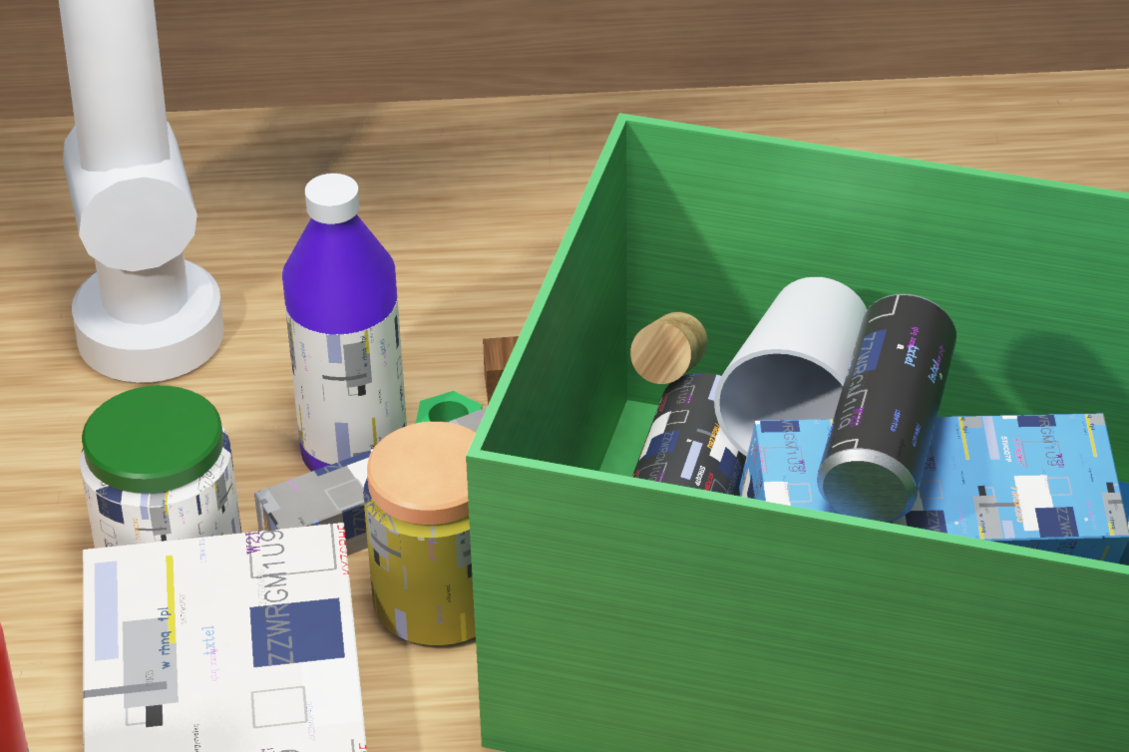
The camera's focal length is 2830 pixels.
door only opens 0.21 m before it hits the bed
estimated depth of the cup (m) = 1.64
